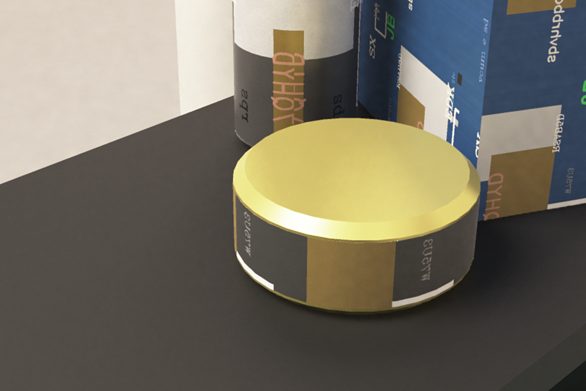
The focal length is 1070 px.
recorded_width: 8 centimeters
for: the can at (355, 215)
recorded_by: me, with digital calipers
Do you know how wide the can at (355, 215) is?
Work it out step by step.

Actual size = 8.0 cm (as stated)
So the width is 8.0 cm.
